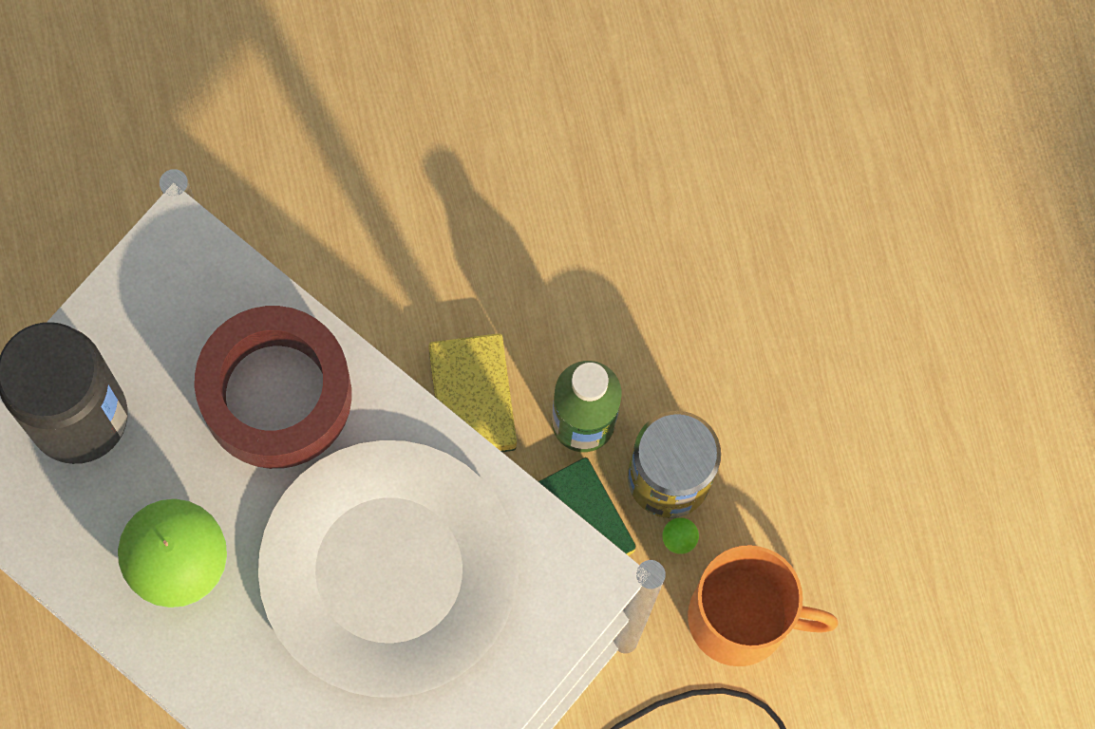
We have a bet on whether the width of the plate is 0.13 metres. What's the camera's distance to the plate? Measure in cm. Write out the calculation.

Real span: about 19.0 cm
Edges: (258, 569), (518, 569)
Apparent span = 518 - 258 = 260 px
Focal length: about 2620 px
Distance from the camera = focal length * real span / apparent span = 2620 * 19.0 / 260 = 191.5 cm
